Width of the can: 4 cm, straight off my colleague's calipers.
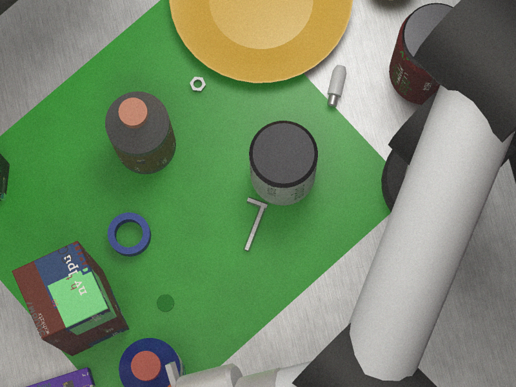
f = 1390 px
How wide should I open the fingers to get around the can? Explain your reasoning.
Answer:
True size = 4.0 cm, as given
There's nothing to calculate: the width is 4.0 cm.
